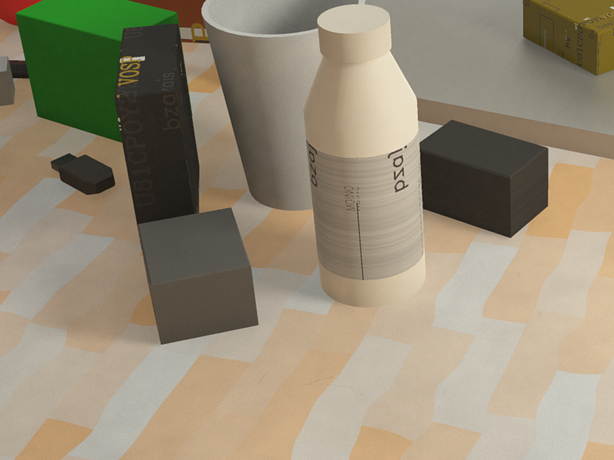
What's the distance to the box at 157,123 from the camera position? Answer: 24.6 inches.
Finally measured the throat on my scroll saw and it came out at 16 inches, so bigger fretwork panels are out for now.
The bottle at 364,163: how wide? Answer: 1.9 inches.
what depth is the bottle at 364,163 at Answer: 22.5 inches.
